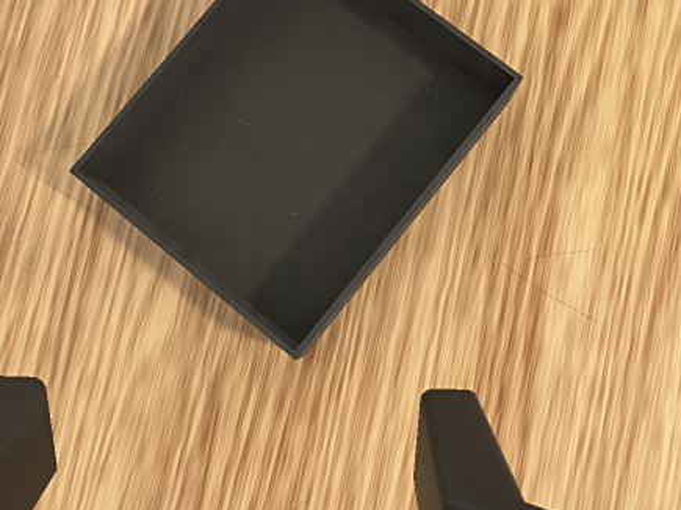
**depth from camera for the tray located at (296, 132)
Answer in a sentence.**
The z-distance from the camera to the tray located at (296, 132) is 241 mm.

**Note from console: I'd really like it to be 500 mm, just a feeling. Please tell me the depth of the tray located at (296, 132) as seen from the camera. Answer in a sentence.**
In camera coordinates, the tray located at (296, 132) has a depth of 241 mm.

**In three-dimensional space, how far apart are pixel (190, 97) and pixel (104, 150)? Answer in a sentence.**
A straight line from pixel (190, 97) to pixel (104, 150) would be 39 mm long.

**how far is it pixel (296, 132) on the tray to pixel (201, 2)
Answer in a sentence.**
In the real scene, pixel (296, 132) on the tray and pixel (201, 2) are separated by 66 mm, point to point.

